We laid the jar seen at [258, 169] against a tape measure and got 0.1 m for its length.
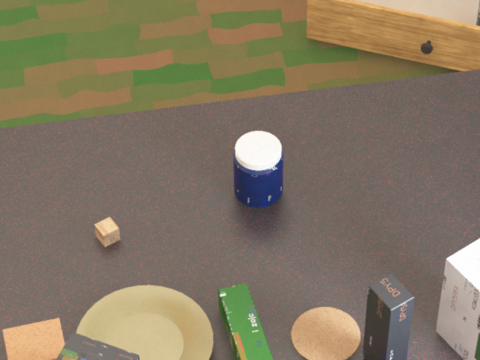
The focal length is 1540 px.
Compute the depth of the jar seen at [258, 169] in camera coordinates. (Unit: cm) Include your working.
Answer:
True span: about 10.0 cm (as stated)
Edge pixels: (258, 131), (258, 207)
Apparent span = 207 - 131 = 76 px
Distance = focal length * true span / apparent span = 1540 * 10.0 / 76 = 202.6 cm
